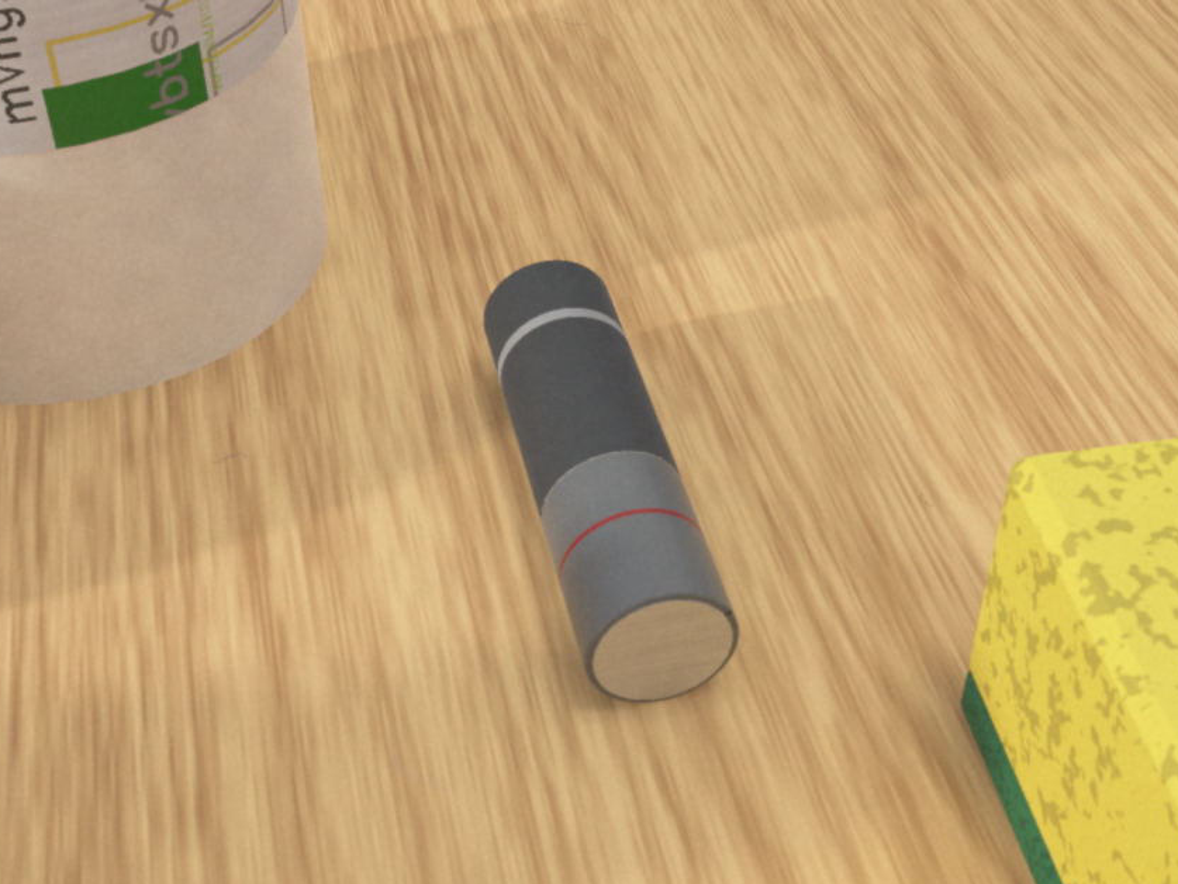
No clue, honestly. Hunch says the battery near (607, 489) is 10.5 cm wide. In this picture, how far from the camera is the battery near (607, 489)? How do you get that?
Real span ~ 1.8 cm
Endpoints: (536, 503), (672, 457)
Span in pixels = sqrt((672 - 536)**2 + (503 - 457)**2) = 144 px
Focal length ~ 1740 px
Distance from the camera = focal length * real span / span in pixels = 1740 * 1.8 / 144 = 21.8 cm
